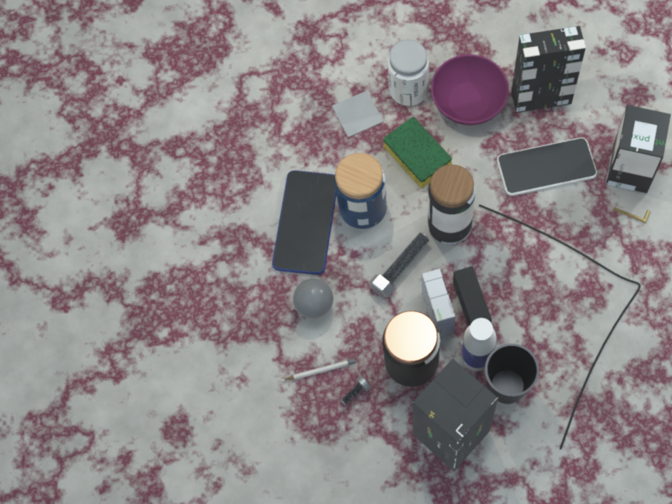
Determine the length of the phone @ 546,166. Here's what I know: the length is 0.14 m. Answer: 0.14 m
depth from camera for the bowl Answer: Approx. 1.76 m
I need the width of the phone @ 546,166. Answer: Approx. 0.07 m
